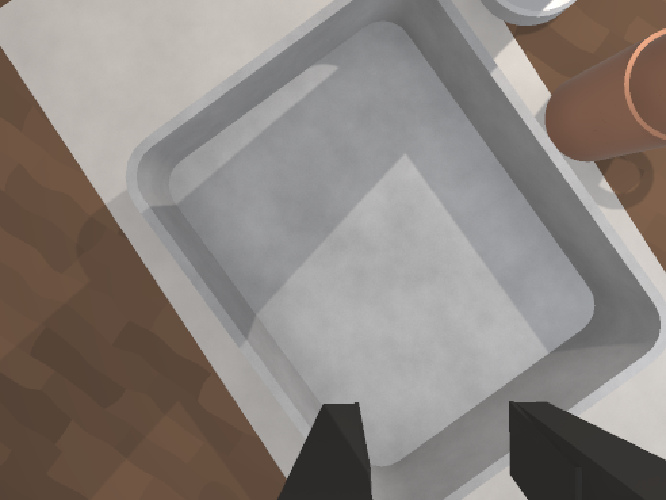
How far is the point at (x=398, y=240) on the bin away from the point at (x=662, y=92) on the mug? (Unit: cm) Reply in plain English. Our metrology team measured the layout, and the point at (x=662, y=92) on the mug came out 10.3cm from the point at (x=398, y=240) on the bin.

10.3 cm, as you mentioned.

